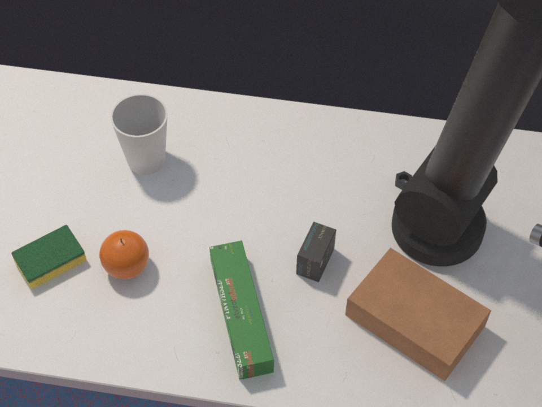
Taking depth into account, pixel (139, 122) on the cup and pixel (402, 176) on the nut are 0.44 m apart.
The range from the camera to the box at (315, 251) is 1.44 m.
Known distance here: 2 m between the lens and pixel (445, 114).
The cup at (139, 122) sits 1.59 m from the camera.
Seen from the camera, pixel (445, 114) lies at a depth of 2 m.
